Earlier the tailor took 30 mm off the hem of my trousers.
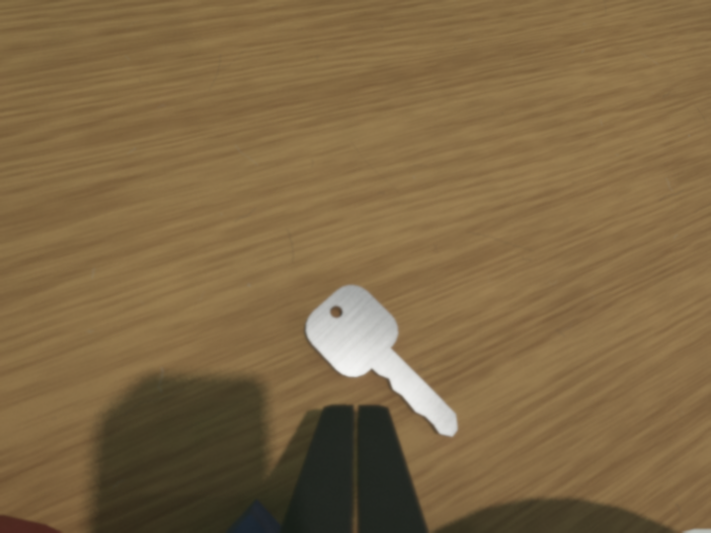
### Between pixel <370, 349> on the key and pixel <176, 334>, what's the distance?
about 56 mm

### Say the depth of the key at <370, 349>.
about 122 mm

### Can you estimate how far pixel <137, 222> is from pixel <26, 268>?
about 32 mm

